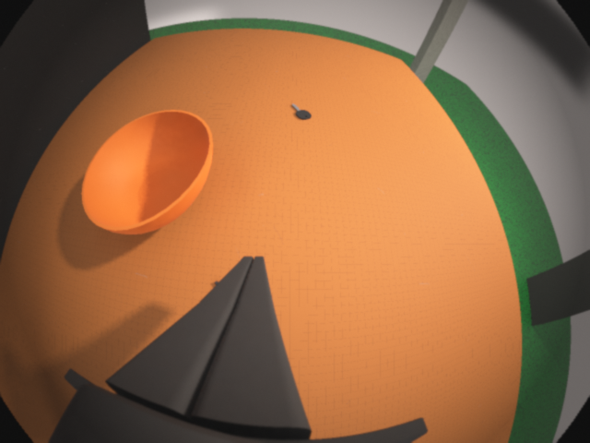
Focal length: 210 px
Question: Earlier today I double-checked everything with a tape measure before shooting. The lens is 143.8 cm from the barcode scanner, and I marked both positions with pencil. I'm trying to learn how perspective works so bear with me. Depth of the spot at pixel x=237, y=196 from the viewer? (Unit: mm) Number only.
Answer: 223

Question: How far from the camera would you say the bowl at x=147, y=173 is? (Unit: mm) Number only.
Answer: 213

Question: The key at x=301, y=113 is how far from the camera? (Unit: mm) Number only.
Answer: 297

